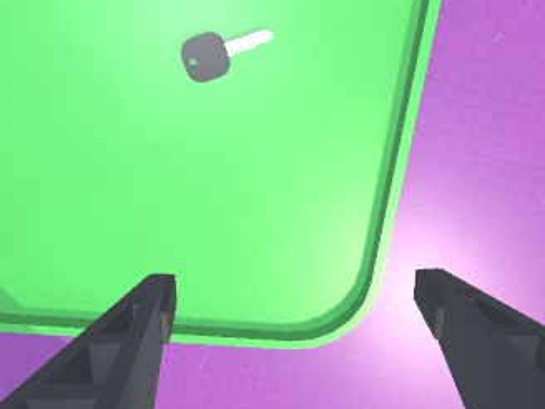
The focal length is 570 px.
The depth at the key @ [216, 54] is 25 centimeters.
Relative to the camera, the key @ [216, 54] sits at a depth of 25 centimeters.
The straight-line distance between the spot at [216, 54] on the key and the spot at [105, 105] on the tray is 6 centimeters.
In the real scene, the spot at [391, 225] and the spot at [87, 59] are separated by 16 centimeters, point to point.
